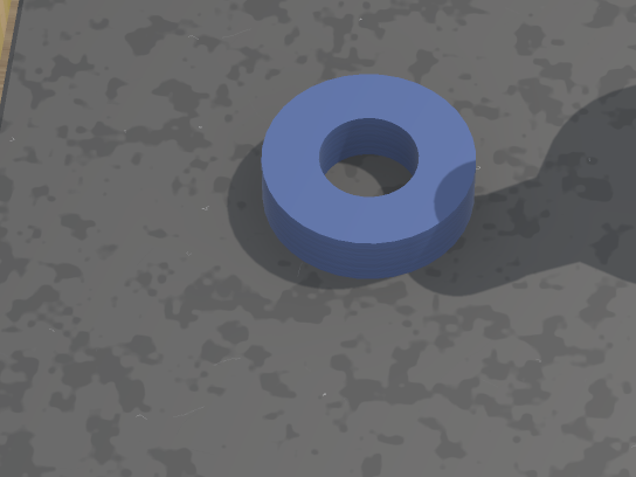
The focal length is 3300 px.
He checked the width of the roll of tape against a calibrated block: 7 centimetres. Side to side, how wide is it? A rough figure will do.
7 centimetres

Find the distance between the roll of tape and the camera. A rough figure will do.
107 centimetres

